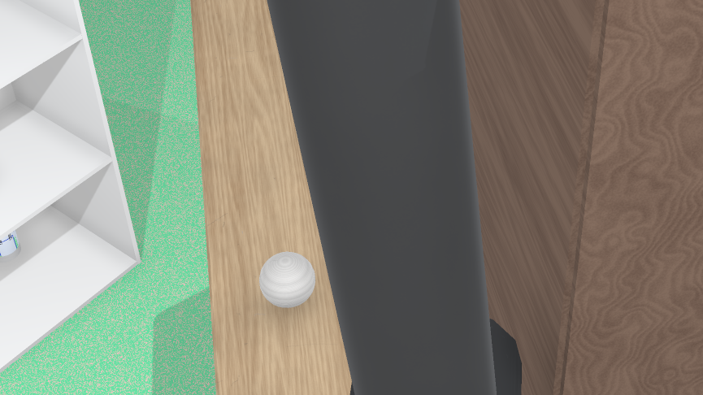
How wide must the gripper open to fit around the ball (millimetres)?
Approx. 39 mm
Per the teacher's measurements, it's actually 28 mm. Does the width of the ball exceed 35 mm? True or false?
False
